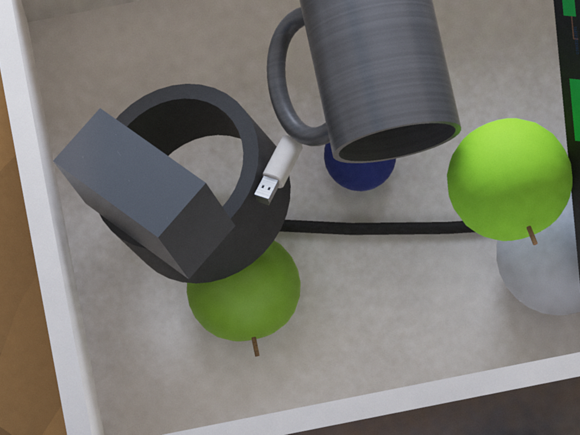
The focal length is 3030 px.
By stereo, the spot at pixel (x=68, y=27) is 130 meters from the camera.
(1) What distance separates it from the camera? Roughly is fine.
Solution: It looks closer to 1.7 meters, so I'd double-check that 130 meters.
